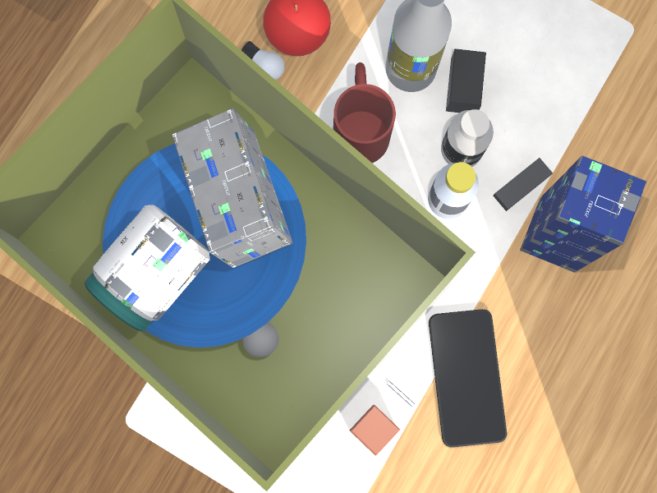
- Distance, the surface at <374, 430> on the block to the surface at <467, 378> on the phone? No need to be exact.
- ~12 centimetres
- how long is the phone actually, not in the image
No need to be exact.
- ~15 centimetres
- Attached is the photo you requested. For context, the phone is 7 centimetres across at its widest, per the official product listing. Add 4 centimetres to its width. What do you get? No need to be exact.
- 11 centimetres
